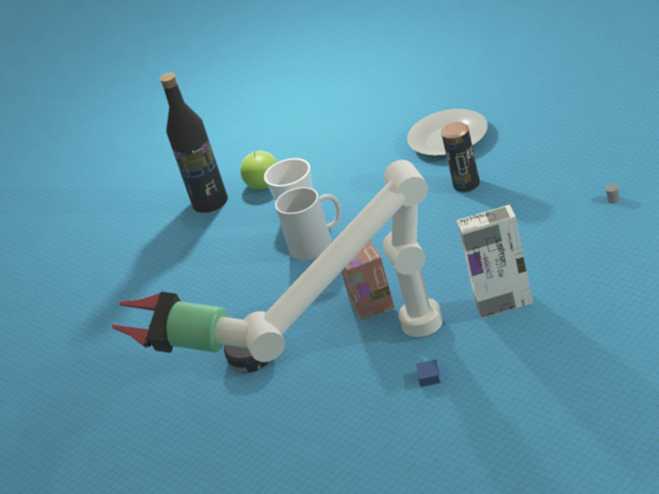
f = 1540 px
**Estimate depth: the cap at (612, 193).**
2.8 meters.

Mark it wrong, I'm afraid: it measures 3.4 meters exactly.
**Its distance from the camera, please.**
3.4 meters.

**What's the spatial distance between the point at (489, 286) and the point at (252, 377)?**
0.5 meters.

